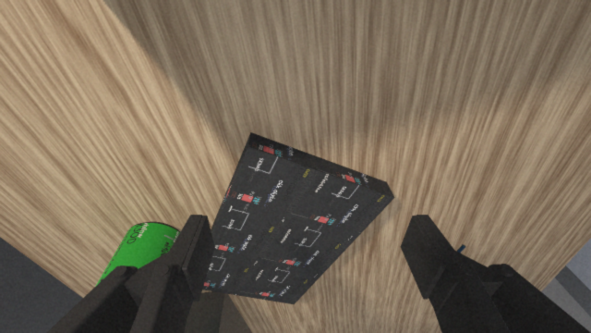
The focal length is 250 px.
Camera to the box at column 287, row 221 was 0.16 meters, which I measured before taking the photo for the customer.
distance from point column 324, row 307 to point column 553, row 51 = 0.27 meters
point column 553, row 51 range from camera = 0.121 meters
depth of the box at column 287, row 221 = 0.16 meters
